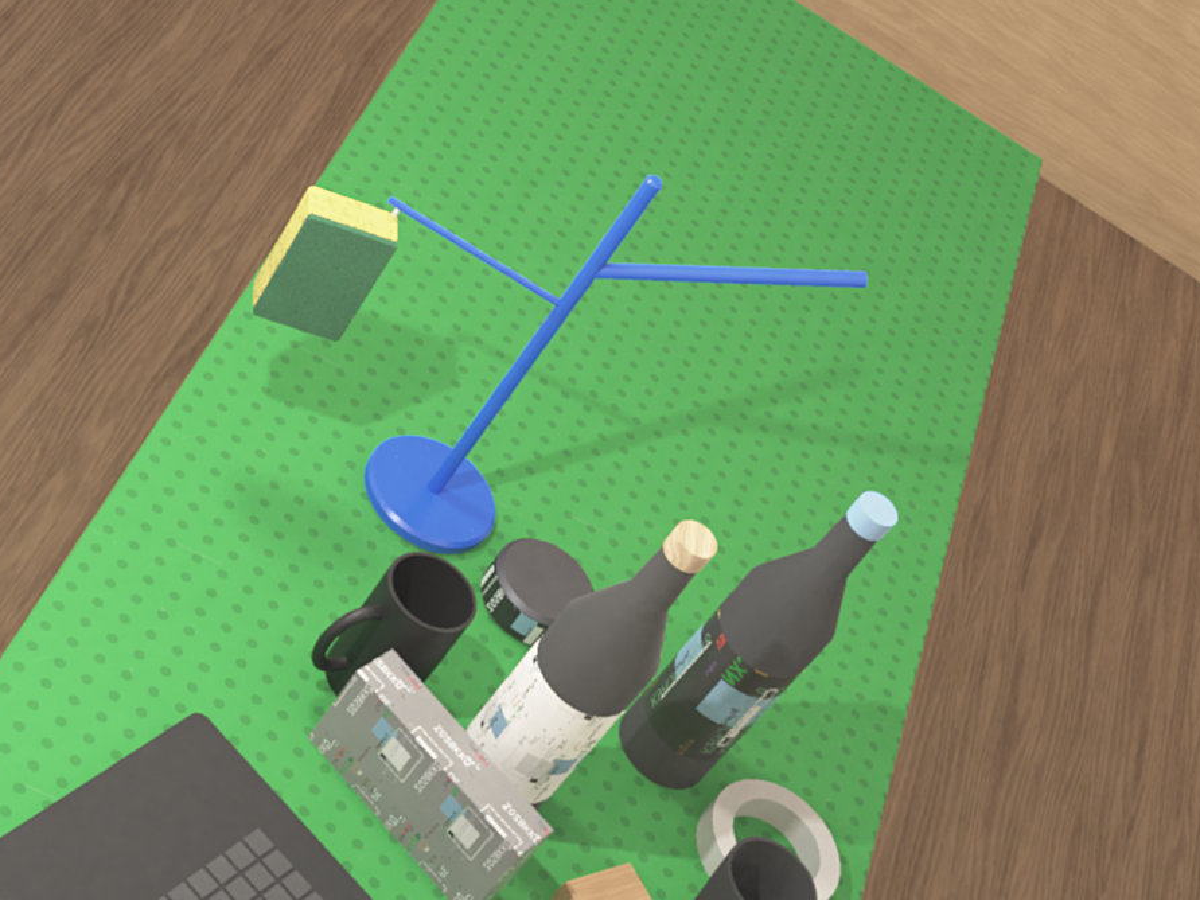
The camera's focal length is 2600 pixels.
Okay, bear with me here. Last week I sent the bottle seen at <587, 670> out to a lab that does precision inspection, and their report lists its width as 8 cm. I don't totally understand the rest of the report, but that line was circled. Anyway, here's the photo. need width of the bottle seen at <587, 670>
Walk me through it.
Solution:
True size = 8.0 cm, as given
So the width is 8.0 cm.
